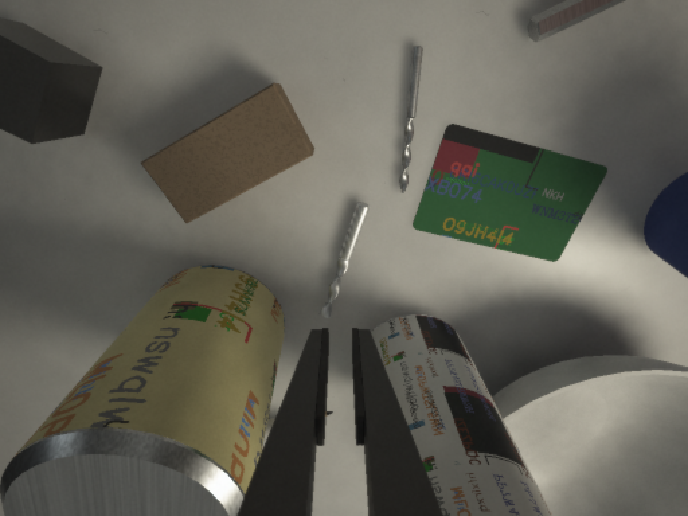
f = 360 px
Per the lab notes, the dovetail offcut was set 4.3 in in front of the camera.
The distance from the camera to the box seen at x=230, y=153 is 6 in.
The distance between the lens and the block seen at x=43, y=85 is 5 in.
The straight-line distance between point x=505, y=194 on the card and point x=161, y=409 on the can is 7 in.
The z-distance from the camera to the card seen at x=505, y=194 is 7 in.
